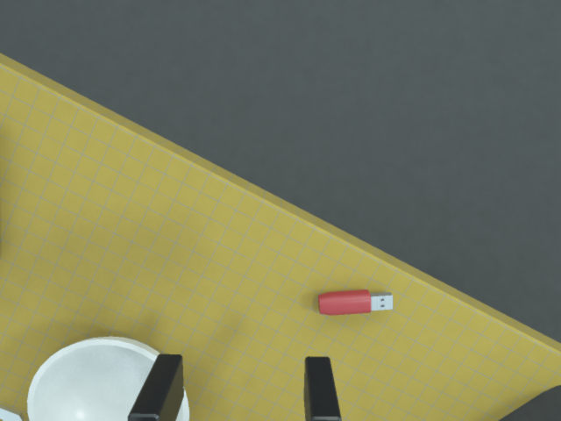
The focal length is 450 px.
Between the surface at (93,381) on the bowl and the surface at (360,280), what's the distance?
Around 162 mm
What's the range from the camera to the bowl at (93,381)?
Around 254 mm
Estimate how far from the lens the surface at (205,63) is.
Around 825 mm
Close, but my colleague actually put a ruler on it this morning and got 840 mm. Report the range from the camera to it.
840 mm
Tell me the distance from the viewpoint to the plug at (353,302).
Around 241 mm
